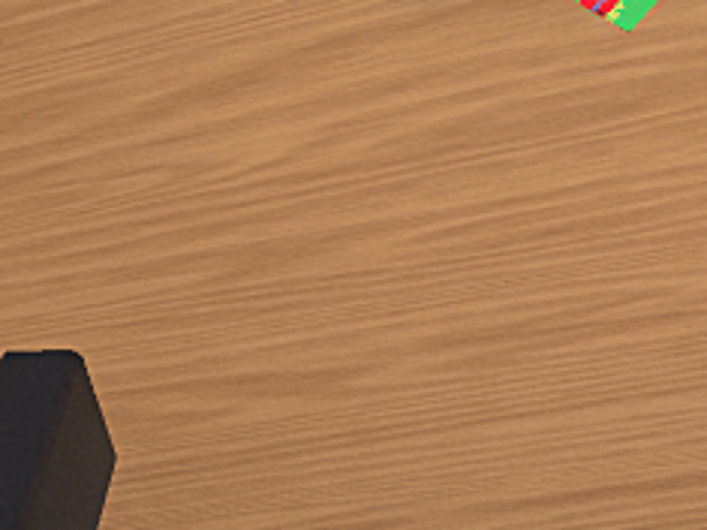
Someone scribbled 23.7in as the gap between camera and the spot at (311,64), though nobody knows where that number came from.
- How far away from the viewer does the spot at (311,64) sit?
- 17.2in
